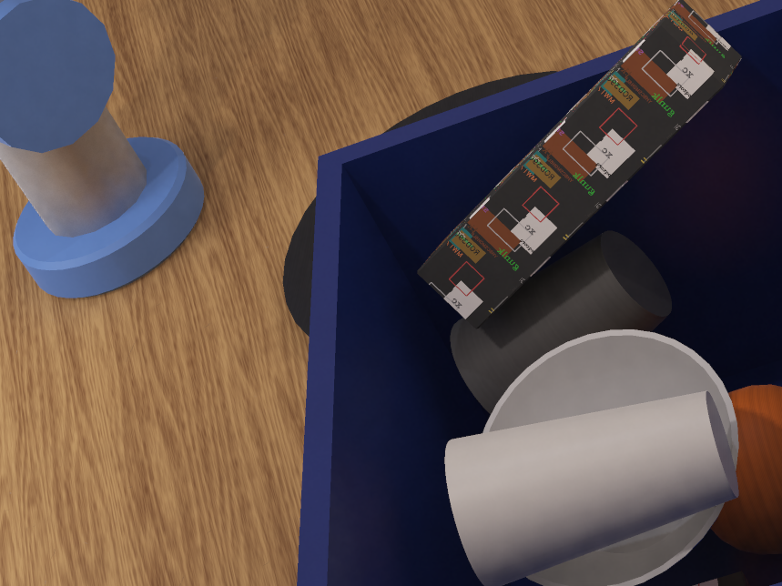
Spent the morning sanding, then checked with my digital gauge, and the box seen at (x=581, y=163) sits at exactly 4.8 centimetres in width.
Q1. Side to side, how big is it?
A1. 4.8 centimetres.

